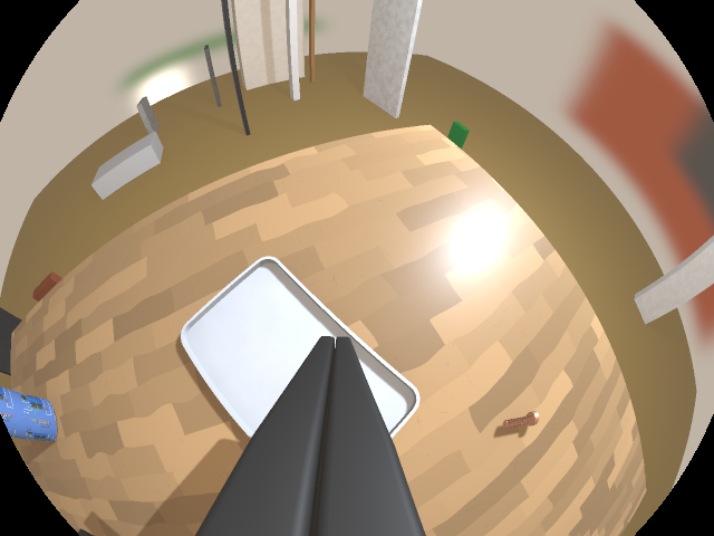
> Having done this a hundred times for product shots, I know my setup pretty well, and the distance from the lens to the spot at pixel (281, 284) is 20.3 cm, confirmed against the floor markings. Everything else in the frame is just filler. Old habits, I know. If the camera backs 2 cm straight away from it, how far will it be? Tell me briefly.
That would be 22.3 cm.
